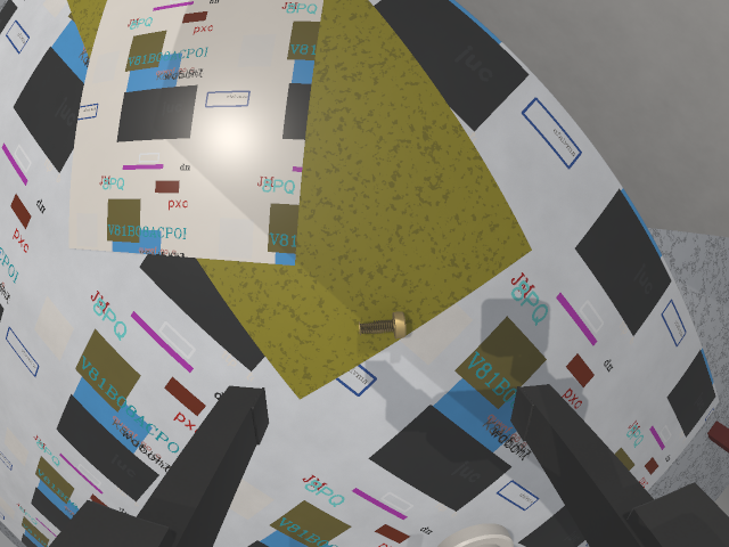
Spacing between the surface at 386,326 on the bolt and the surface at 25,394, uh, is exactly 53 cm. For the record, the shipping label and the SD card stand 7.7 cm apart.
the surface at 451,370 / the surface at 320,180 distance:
22.3 cm.
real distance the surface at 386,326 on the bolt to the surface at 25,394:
53 cm.
